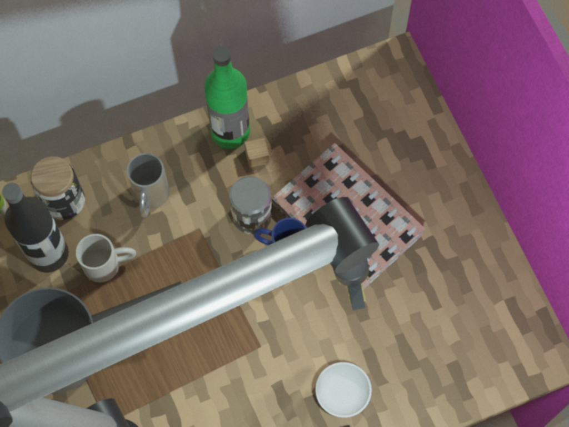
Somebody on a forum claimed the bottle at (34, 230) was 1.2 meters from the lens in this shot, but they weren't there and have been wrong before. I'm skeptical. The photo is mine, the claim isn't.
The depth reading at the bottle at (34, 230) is 1.9 meters.
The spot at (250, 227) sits 2.1 meters from the camera.
